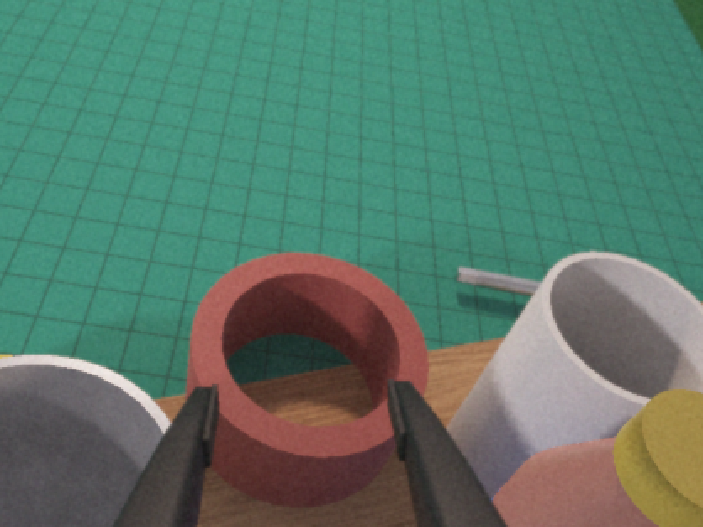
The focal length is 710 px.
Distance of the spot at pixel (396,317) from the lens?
about 319 millimetres
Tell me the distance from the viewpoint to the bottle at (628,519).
about 168 millimetres
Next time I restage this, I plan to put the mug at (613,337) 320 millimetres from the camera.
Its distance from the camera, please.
about 304 millimetres
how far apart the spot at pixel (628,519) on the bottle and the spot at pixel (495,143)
about 365 millimetres
